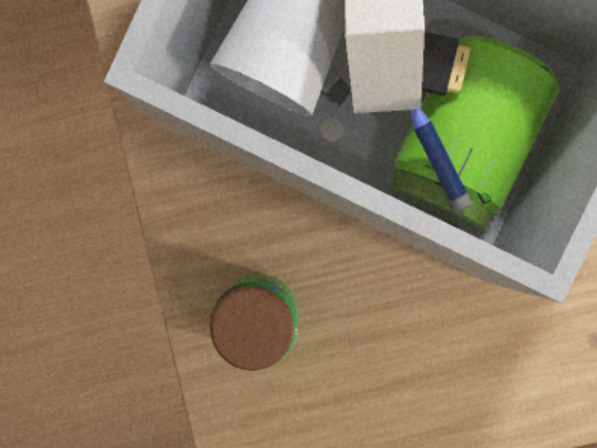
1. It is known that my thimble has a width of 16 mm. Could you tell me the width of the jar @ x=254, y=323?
Just about 58 mm.
